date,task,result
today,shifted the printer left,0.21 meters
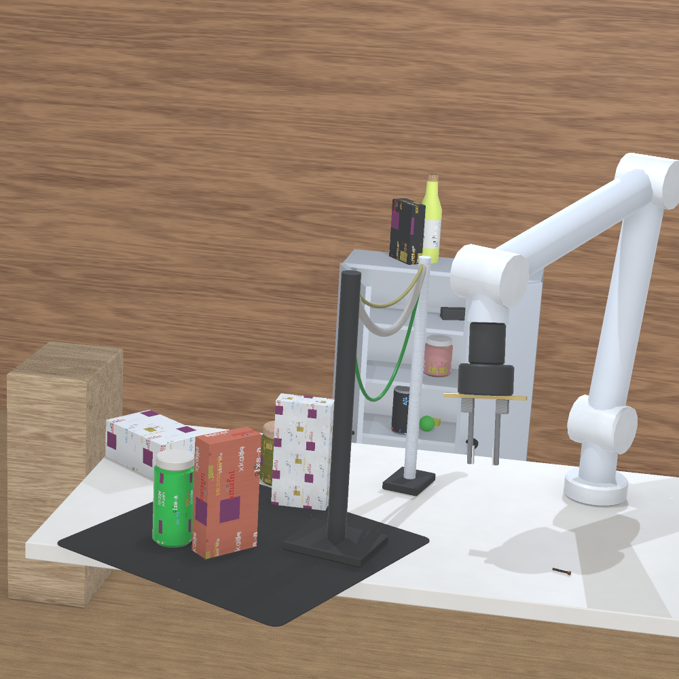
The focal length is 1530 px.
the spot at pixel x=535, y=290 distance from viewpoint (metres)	3.87
